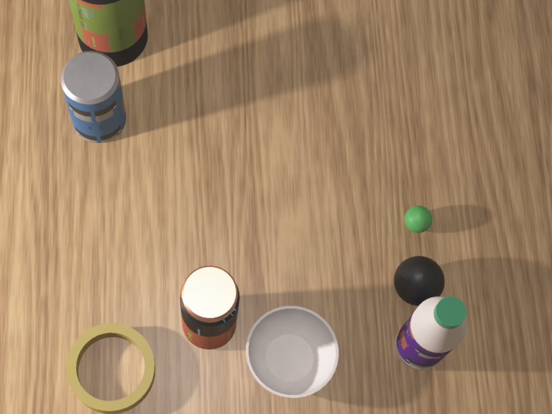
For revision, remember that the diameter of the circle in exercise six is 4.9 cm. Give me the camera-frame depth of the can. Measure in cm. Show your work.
True size ≈ 6.3 cm
Edges: (66, 104), (121, 90)
Apparent size = √((121 - 66)² + (104 - 90)²) = 57 px
Focal length ≈ 1070 px
Depth = focal length · true size / apparent size = 1070 · 6.3 / 57 = 118.3 cm
